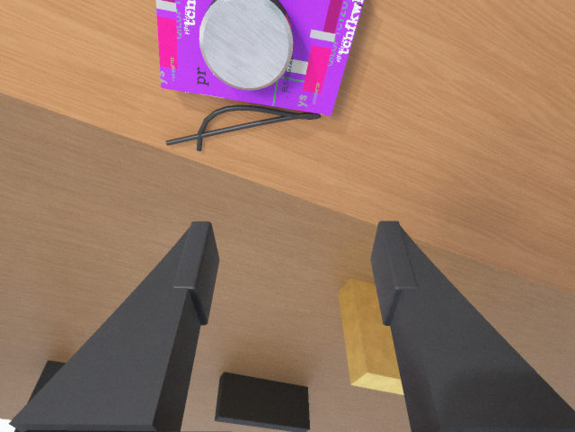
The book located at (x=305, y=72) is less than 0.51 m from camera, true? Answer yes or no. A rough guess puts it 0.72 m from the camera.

yes

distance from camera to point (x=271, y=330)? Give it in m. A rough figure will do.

2.42

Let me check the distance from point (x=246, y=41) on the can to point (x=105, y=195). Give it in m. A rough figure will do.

1.49

